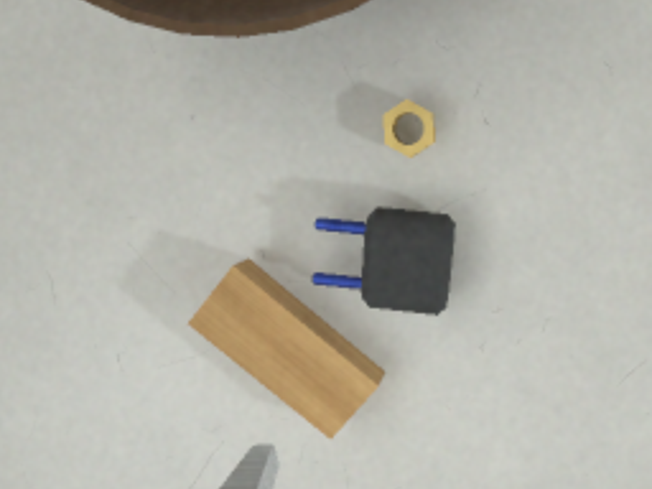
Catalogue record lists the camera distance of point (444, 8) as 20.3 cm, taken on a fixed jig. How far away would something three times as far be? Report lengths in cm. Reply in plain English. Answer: That comes to 60.9 cm.
